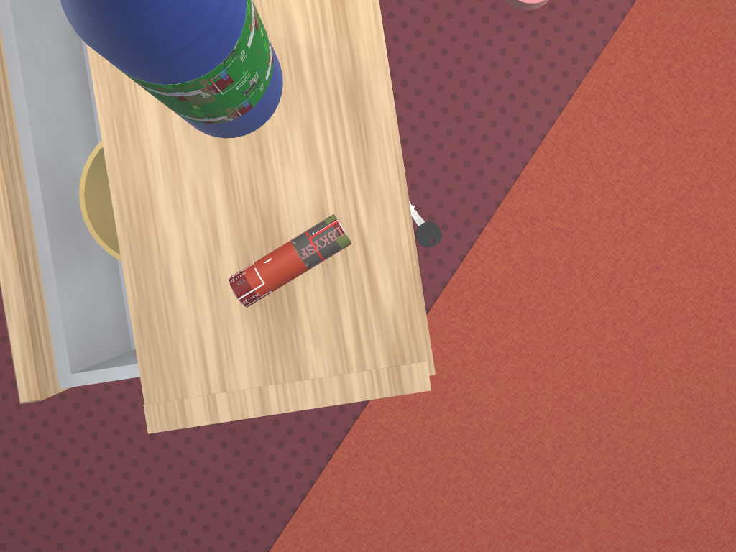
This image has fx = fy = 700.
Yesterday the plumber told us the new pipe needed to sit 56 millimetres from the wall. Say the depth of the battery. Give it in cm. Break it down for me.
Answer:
Actual span ≈ 1.8 cm
Endpoints: (279, 246), (297, 276)
Span in pixels = sqrt((297 - 279)^2 + (276 - 246)^2) = 35 px
Distance from the camera = focal length * actual span / span in pixels = 700 * 1.8 / 35 = 36.0 cm
